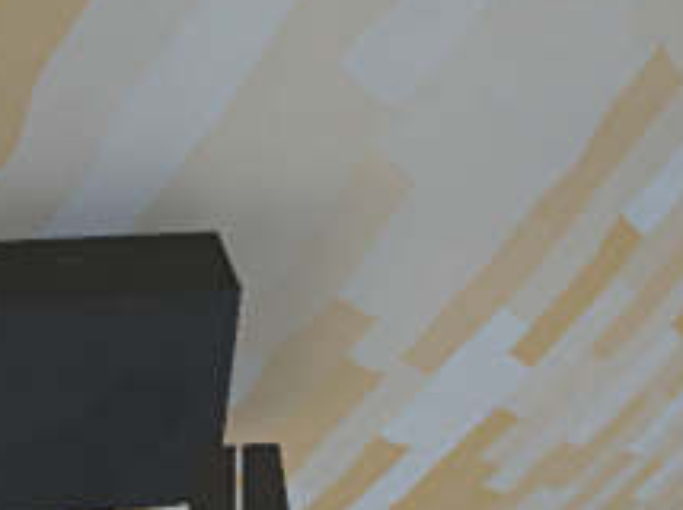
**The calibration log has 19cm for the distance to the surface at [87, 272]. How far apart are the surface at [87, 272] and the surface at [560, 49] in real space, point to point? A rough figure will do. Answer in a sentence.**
I get 19cm.

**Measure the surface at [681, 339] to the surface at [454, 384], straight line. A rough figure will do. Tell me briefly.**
Straight line: 17cm.

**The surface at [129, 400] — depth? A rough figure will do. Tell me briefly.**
20cm.

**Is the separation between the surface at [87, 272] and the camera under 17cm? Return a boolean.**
false

